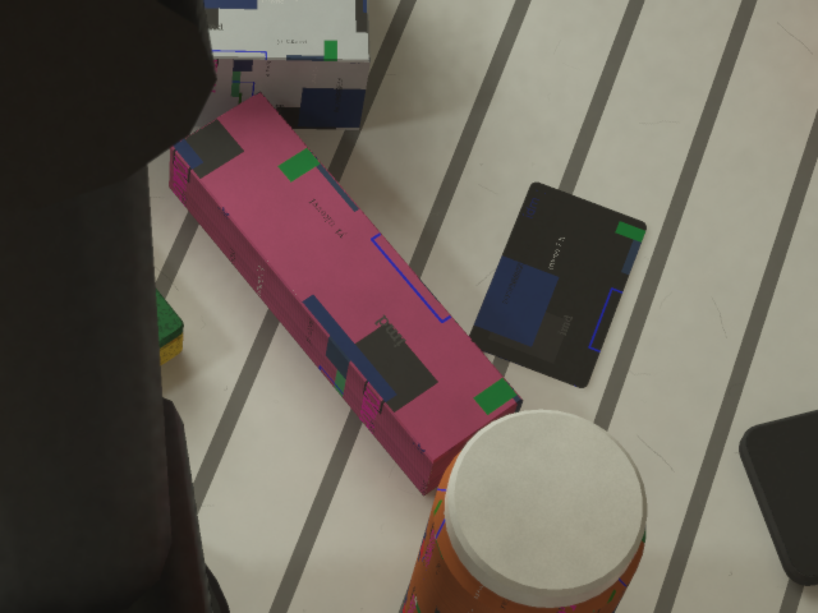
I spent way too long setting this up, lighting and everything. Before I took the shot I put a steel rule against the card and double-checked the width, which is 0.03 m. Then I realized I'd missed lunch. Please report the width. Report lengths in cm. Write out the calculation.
Real size = 3.0 cm (given)
Answer: 3.0 cm
